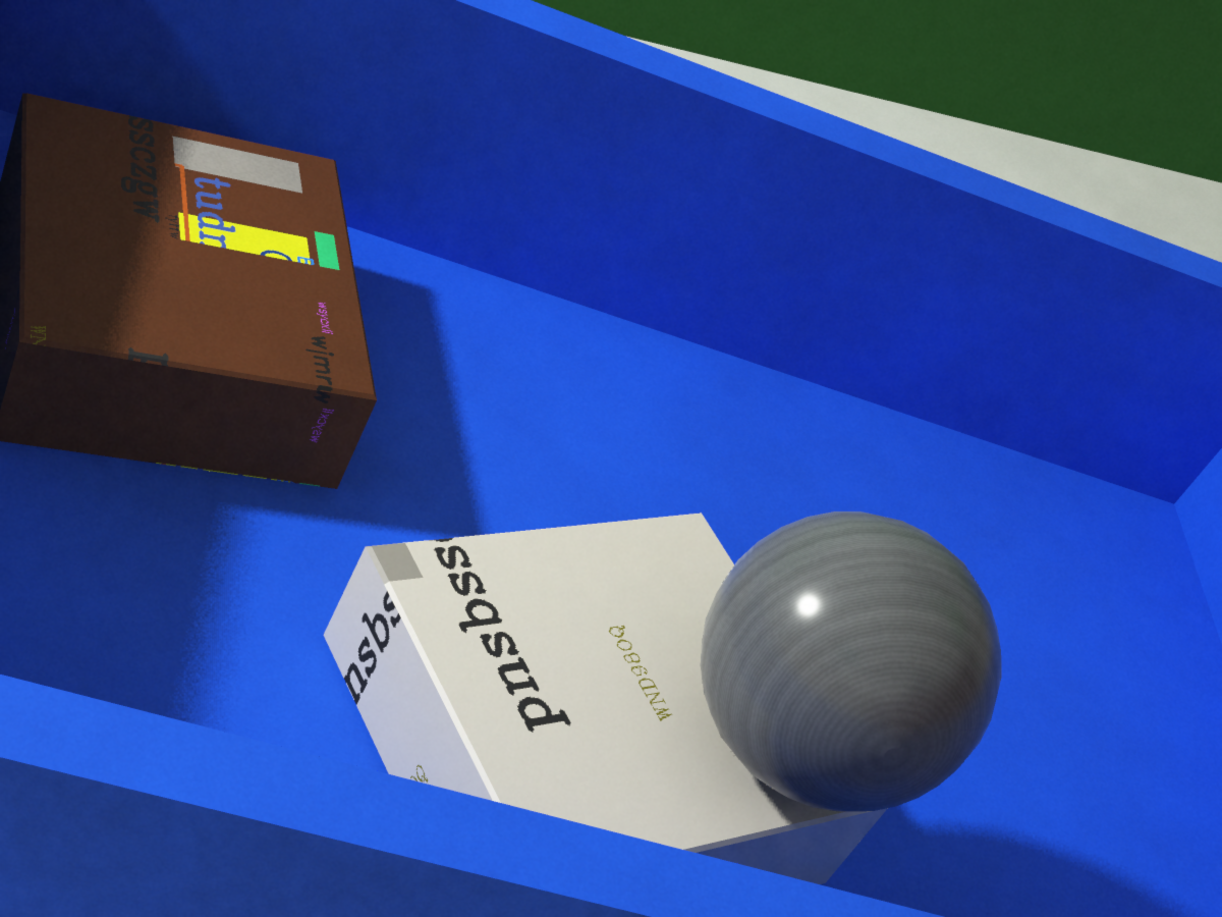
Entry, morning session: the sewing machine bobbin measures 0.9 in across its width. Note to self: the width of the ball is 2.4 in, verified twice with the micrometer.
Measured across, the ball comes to 2.4 in.
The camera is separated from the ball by 14.5 in.
